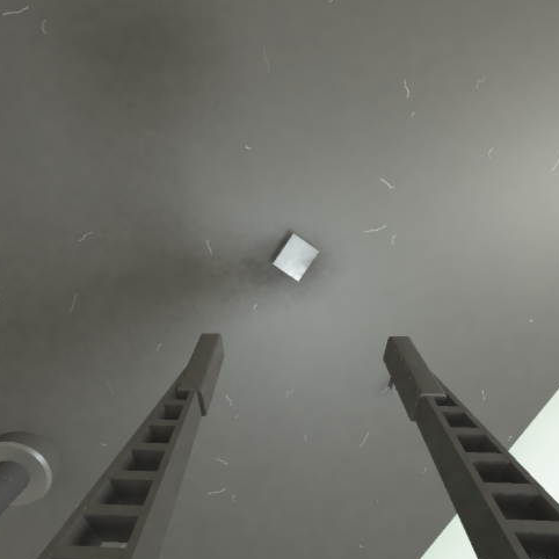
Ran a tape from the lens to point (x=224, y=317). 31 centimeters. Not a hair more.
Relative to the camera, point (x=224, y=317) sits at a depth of 31 centimeters.
